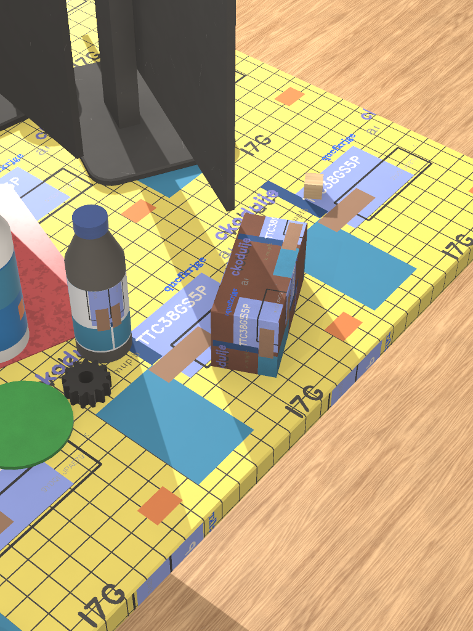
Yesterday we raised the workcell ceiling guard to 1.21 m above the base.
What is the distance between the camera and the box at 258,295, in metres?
1.025
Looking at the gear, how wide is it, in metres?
0.043
